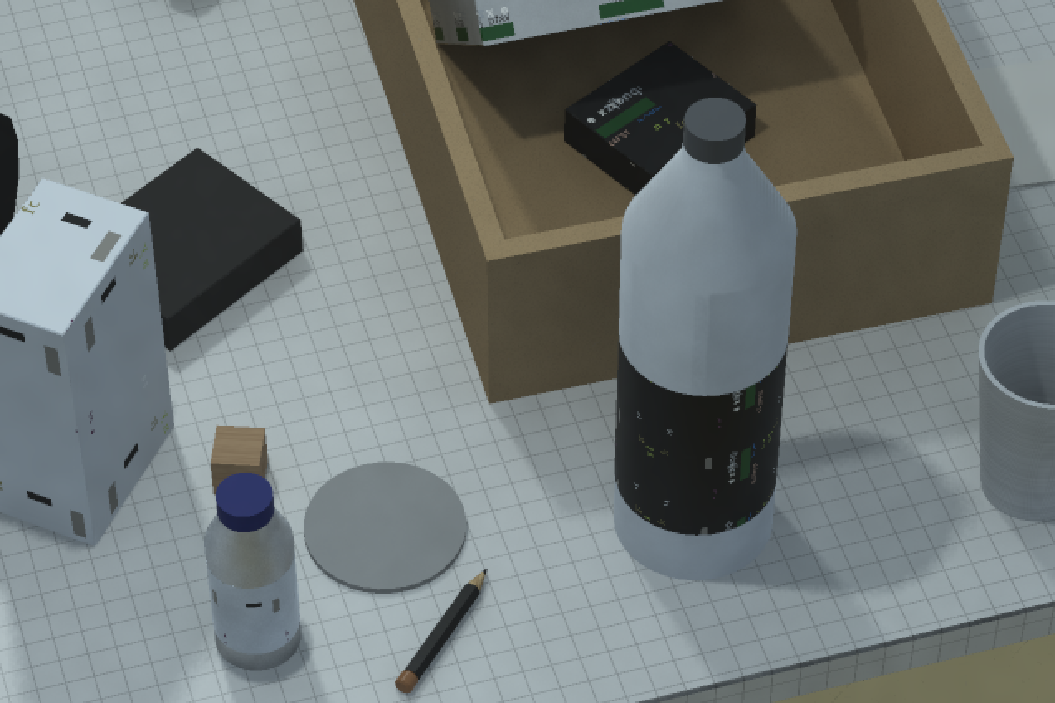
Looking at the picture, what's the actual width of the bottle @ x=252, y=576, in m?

Around 0.05 meters, I'd say.

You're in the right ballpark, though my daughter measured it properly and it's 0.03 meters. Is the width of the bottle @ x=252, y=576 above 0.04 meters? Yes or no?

no

